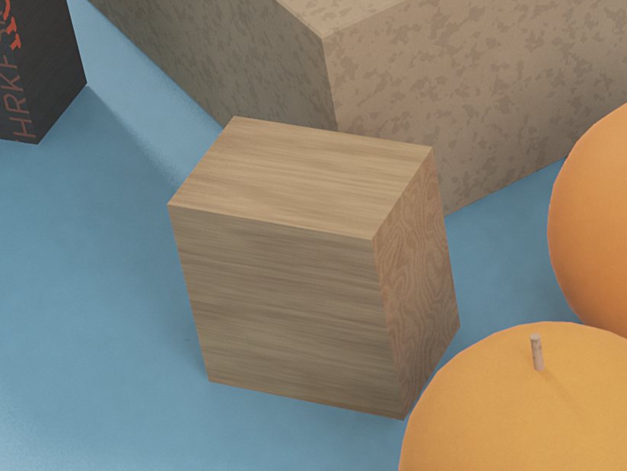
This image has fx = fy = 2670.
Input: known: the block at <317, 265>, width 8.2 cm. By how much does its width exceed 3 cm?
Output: 5.2 cm.
